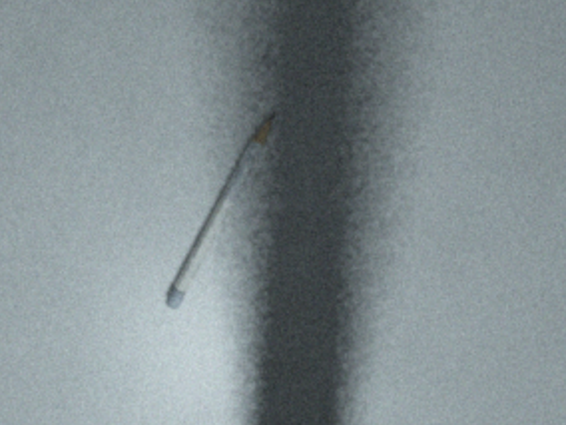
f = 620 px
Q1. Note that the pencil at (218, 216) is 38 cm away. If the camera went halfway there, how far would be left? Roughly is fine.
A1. 19 cm.

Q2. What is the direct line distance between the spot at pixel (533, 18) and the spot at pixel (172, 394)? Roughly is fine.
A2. Approx. 33 cm.

